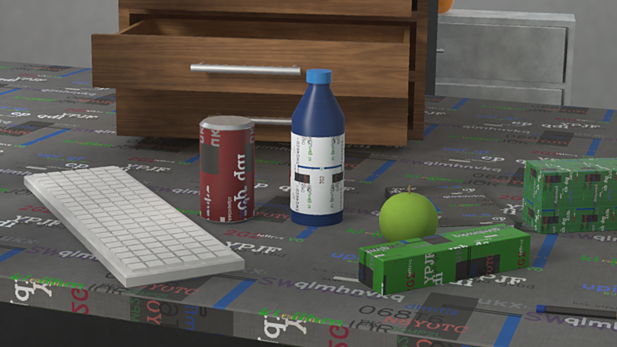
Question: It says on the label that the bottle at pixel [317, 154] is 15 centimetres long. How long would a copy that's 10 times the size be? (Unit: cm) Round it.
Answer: 150 centimetres.

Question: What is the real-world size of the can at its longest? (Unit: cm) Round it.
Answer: 10 centimetres.

